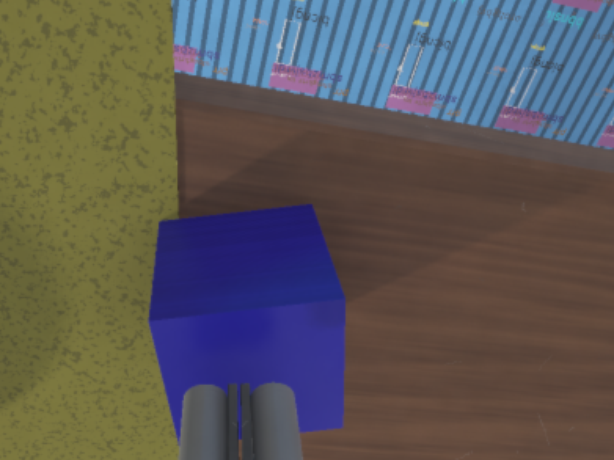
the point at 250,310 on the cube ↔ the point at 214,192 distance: 4.9 cm
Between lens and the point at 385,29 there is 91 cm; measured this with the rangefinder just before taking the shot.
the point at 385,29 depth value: 91 cm
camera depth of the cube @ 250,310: 13.3 cm
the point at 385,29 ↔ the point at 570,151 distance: 76.2 cm
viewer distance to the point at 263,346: 14 cm
